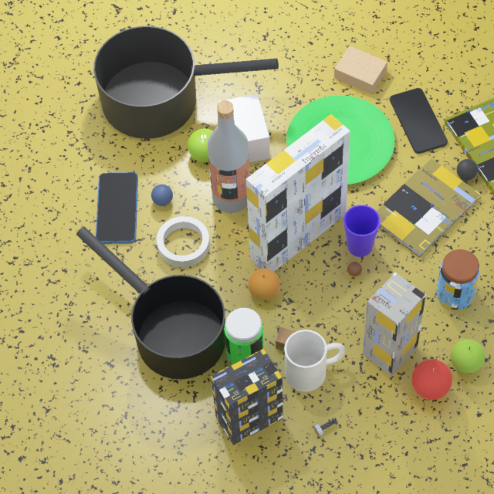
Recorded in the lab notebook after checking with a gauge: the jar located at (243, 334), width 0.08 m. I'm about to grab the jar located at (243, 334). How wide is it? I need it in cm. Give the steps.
Actual span ≈ 8.0 cm (as stated)
No estimate is needed, so the answer is 8.0 cm.
